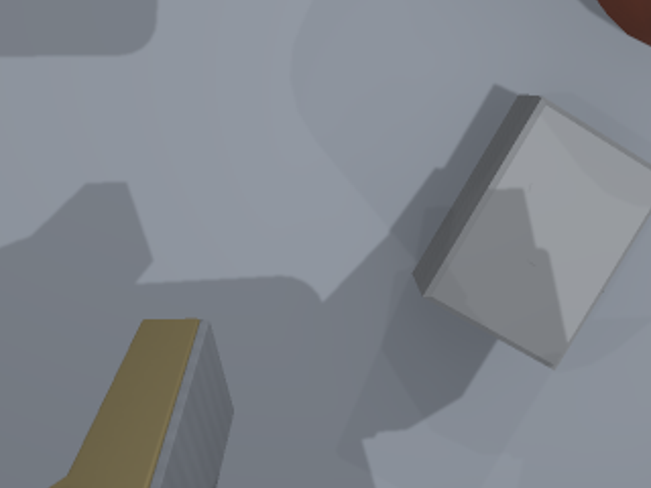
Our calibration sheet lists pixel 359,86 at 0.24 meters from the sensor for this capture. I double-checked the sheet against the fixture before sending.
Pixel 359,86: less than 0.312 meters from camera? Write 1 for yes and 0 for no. 1
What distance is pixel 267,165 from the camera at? 0.244 meters.
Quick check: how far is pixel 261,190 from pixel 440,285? 0.058 meters.
